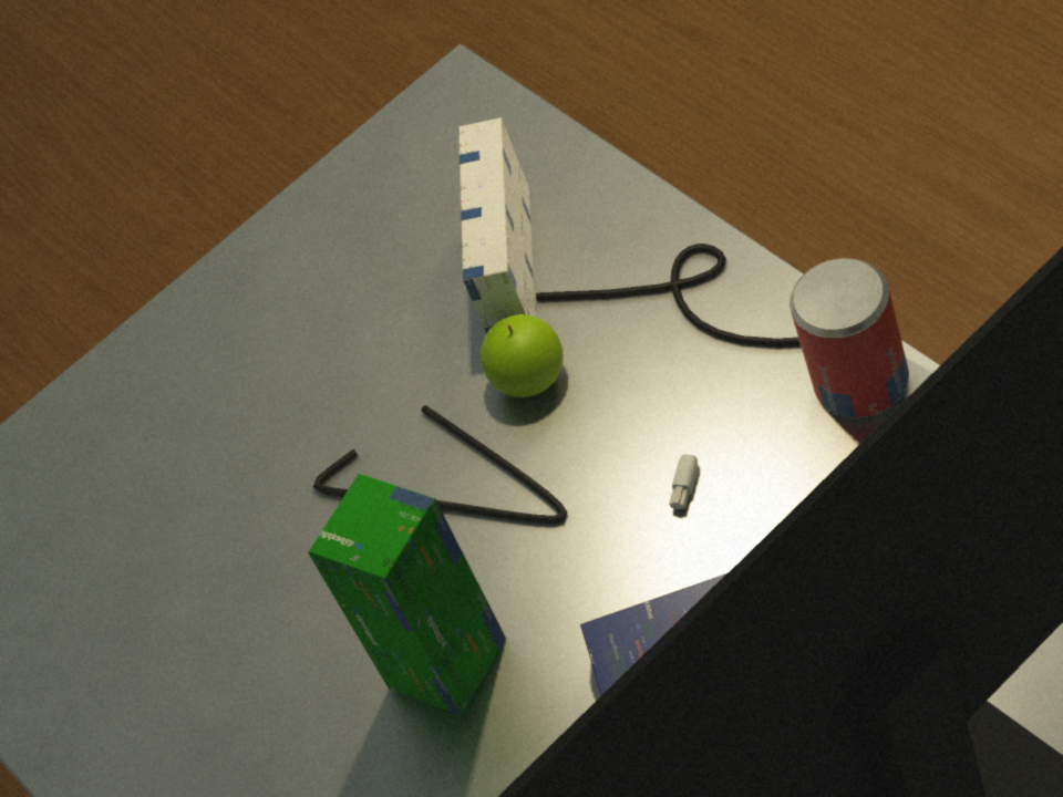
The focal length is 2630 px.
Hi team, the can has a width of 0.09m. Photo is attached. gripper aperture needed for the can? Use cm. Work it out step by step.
Physical size = 9.0 cm (from the question)
No estimate is needed, so the answer is 9.0 cm.
